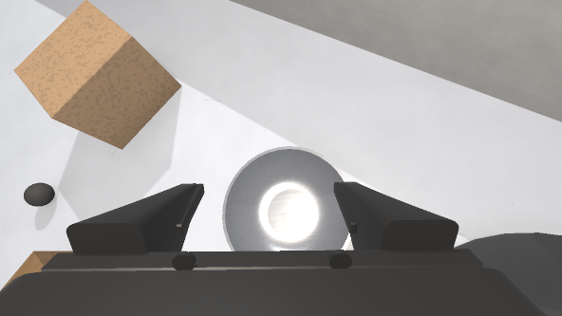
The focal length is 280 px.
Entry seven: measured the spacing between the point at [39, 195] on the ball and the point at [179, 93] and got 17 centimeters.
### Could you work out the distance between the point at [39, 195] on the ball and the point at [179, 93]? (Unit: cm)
17

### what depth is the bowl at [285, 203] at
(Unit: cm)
23

